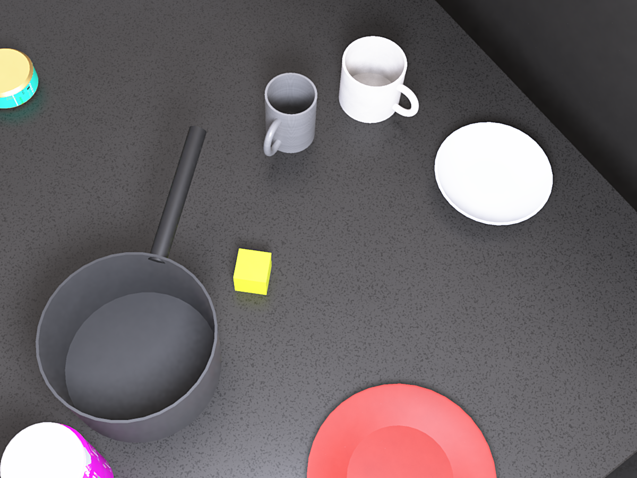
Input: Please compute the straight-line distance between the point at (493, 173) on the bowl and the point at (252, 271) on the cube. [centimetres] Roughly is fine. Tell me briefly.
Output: ~37 centimeters
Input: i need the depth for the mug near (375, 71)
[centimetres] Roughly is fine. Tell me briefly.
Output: It's roughly 122 centimeters from the lens.
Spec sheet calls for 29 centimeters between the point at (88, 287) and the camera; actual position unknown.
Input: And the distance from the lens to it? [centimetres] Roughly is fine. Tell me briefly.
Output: About 99 centimeters from the camera.
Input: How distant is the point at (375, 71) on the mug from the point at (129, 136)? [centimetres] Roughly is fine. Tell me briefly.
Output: Looks like 37 centimeters.
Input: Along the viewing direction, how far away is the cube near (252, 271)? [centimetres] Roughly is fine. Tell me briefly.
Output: 103 centimeters or so.
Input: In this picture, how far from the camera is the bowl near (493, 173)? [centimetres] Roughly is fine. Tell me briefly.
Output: Roughly 115 centimeters.
